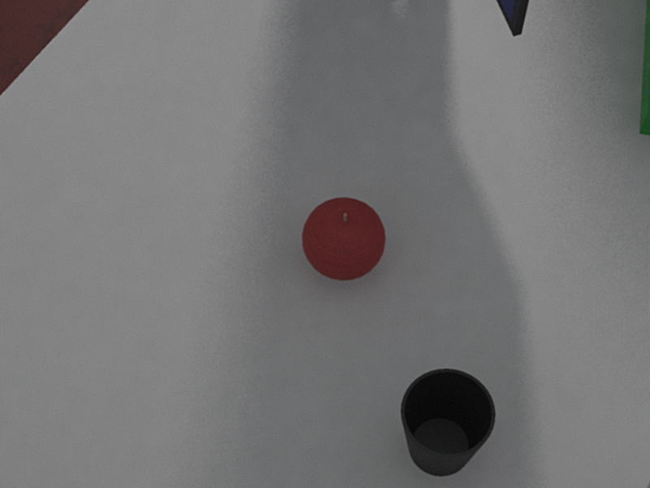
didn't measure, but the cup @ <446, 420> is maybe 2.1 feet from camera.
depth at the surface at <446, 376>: 4.1 feet
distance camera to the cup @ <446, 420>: 4.3 feet
